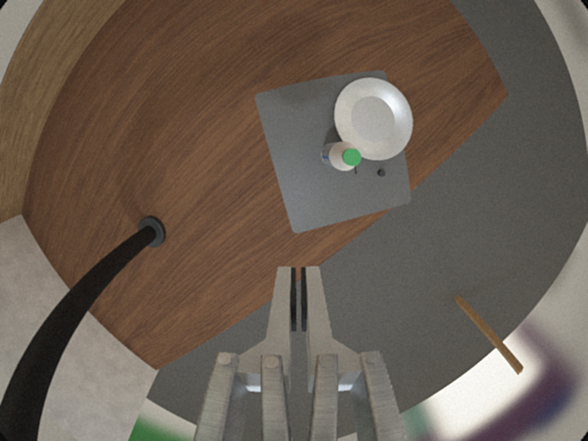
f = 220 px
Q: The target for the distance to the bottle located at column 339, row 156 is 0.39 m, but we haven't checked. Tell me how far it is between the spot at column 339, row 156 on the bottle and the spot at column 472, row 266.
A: About 2.268 m apart.
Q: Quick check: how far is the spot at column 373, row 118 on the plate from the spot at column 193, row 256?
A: The distance is about 0.594 m.
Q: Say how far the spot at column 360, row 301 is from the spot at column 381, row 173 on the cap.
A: About 1.541 m, straight-line.
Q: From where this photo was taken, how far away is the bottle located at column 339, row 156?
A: I'd estimate 0.372 m.
